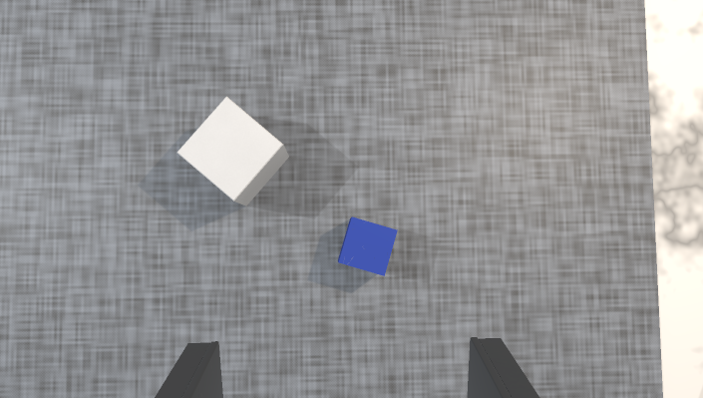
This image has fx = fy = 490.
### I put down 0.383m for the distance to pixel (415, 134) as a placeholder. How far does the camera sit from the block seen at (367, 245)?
0.274m.

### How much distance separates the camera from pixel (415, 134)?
I'd say 0.308m.

